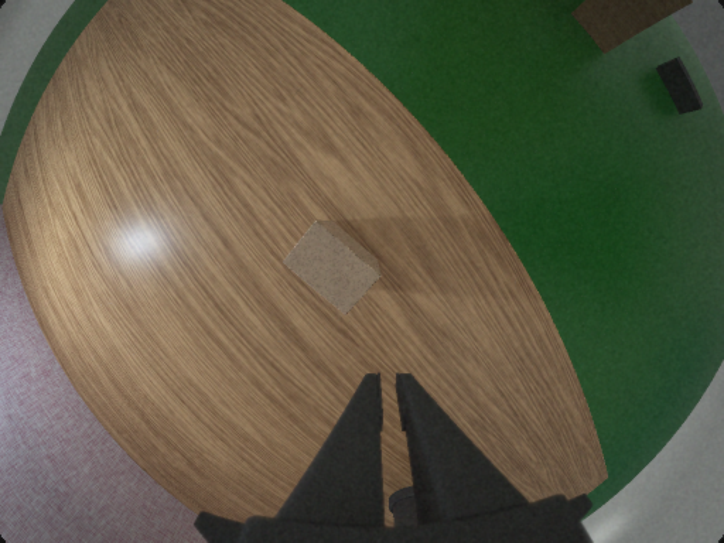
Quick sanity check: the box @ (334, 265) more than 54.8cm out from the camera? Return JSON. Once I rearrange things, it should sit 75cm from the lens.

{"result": false}

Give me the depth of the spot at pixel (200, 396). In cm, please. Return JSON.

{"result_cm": 34.6}

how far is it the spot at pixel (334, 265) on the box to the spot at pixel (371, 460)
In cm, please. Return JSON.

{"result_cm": 15.7}

